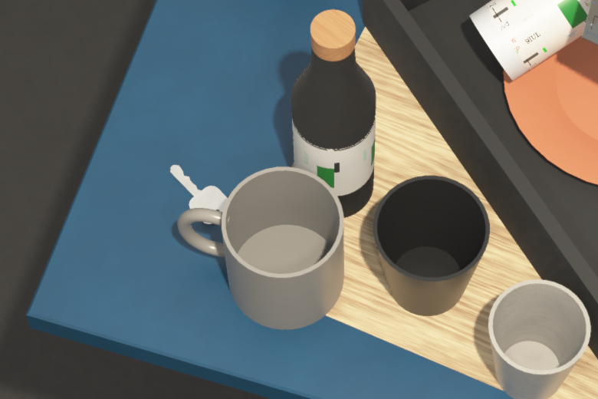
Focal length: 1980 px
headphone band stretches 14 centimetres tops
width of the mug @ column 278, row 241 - 10 centimetres.
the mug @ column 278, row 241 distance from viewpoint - 149 centimetres.
